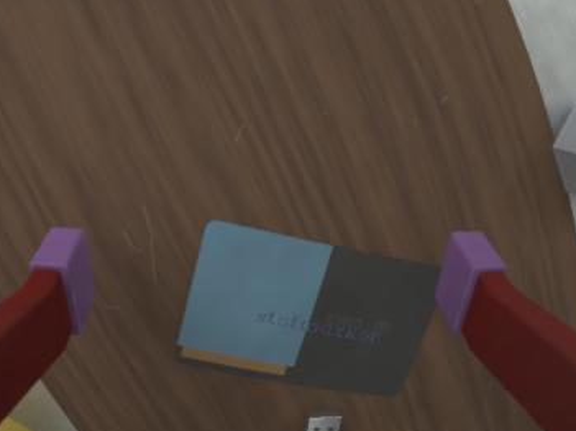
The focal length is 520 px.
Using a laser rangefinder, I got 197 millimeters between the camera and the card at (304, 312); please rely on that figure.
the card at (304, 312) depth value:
197 millimeters.
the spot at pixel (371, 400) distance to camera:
214 millimeters.
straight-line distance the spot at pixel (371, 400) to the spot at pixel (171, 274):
102 millimeters.
